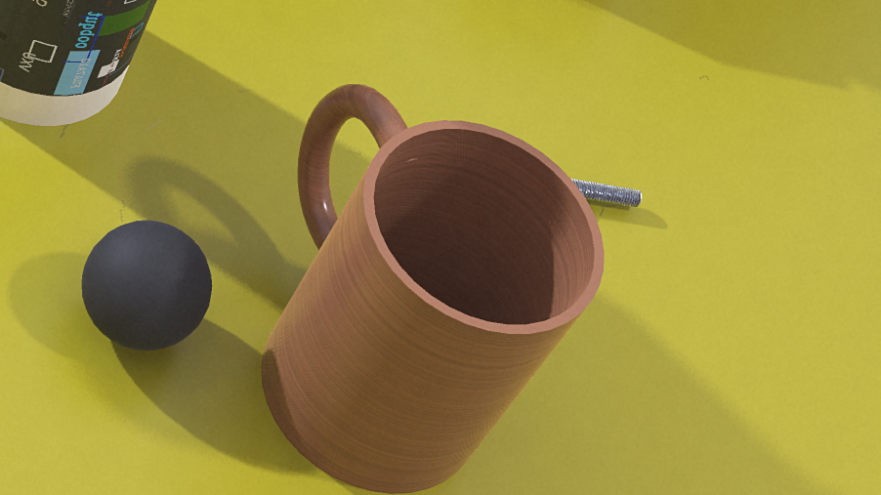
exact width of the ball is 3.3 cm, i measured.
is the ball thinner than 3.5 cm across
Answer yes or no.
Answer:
Yes
